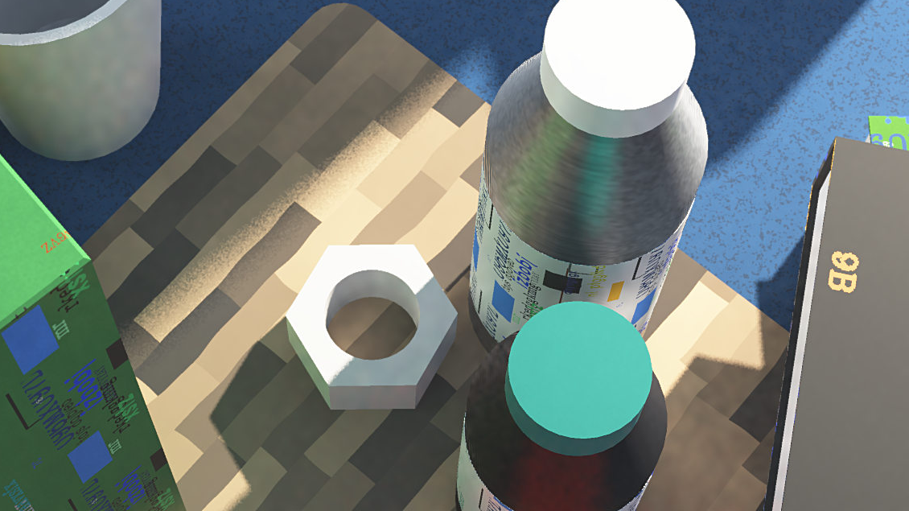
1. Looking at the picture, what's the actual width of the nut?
The nut: about 4.3 cm.
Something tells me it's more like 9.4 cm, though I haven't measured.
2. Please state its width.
I'd estimate 4.3 cm.
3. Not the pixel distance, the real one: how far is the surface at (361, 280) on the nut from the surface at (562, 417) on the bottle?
Around 12.1 cm, point to point.
